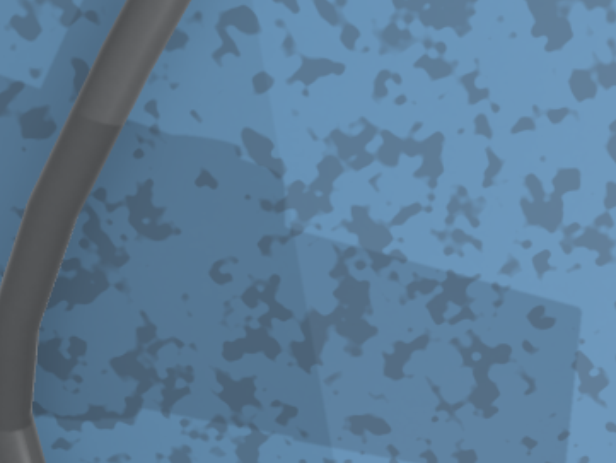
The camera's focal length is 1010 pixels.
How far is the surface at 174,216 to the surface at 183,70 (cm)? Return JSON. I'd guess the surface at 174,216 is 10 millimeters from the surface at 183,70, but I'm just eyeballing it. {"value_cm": 1.6}
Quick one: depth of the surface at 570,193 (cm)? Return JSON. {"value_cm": 11}
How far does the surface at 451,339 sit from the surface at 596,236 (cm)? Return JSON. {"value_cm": 2.1}
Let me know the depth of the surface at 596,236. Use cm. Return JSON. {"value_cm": 11.1}
